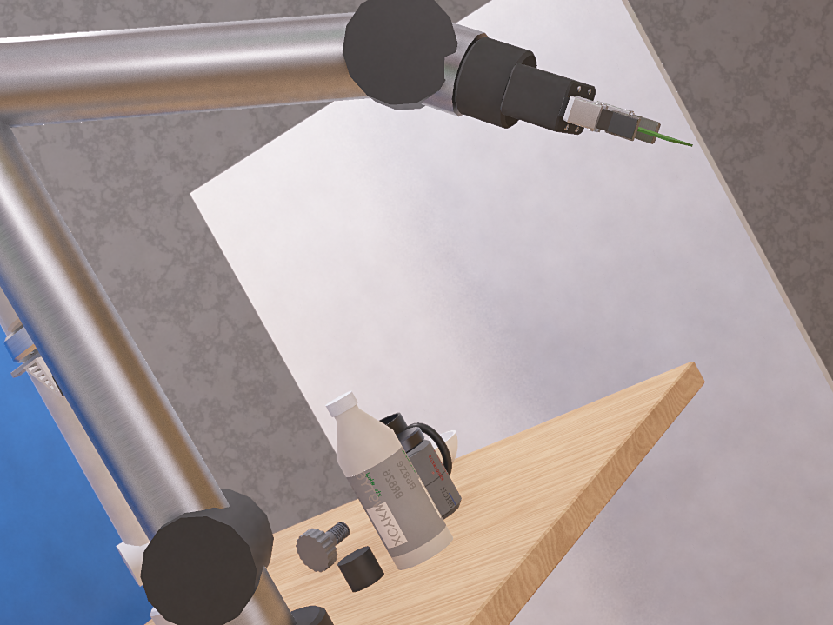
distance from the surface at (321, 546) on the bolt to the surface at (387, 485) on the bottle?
It's about 22 centimeters.

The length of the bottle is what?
18 centimeters, roughly.

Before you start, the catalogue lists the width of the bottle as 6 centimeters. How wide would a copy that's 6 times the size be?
Going by the figure you gave, it's 36 centimeters.

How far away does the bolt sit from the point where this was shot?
That's 155 centimeters.

